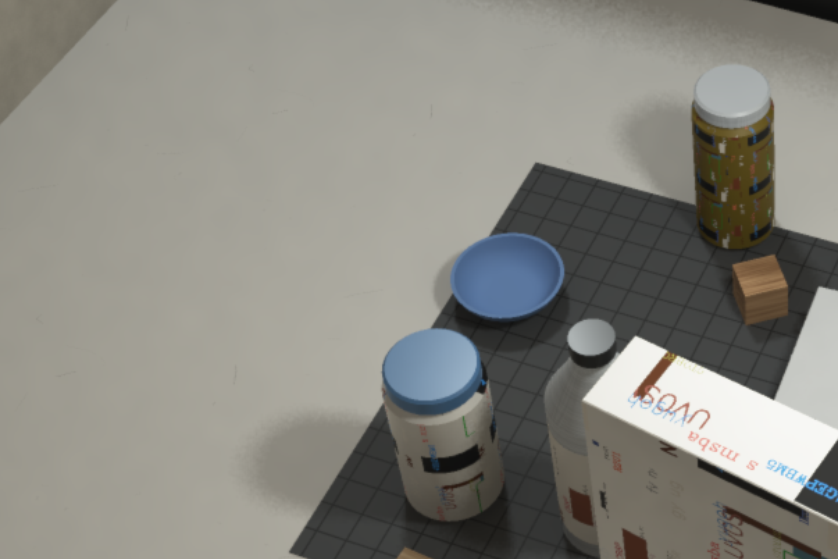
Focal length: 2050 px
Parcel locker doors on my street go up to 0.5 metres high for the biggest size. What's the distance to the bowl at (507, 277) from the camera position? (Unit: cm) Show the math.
Actual span ≈ 8.6 cm
Opposite edges: (450, 277), (563, 277)
Span in pixels = 563 - 450 = 113 px
Depth = focal length * actual span / span in pixels = 2050 * 8.6 / 113 = 156.0 cm
